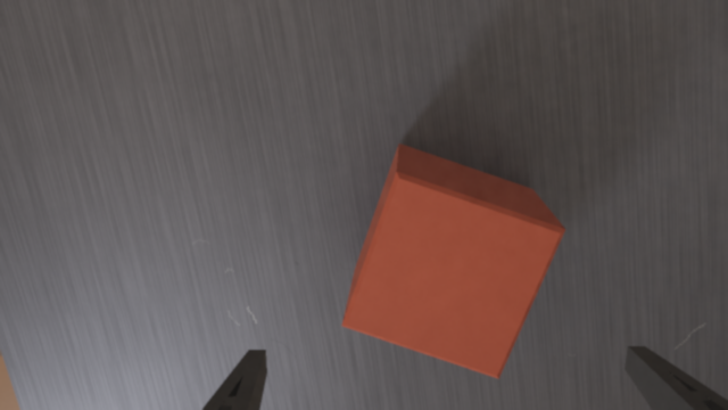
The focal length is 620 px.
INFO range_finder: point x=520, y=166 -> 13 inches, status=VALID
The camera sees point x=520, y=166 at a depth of 13 inches.
